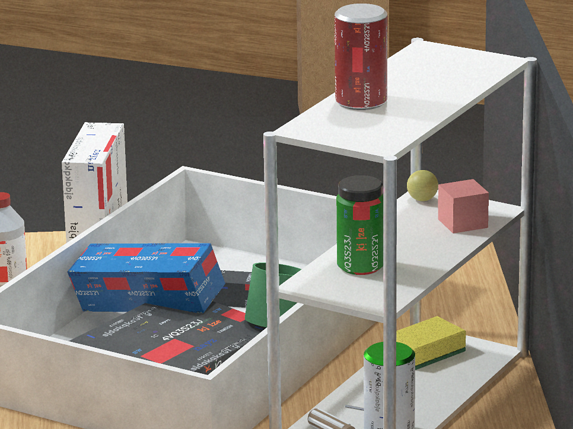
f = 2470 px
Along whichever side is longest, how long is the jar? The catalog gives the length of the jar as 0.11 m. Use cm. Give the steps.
True size ≈ 11.0 cm (as stated)
No estimate is needed, so the answer is 11.0 cm.
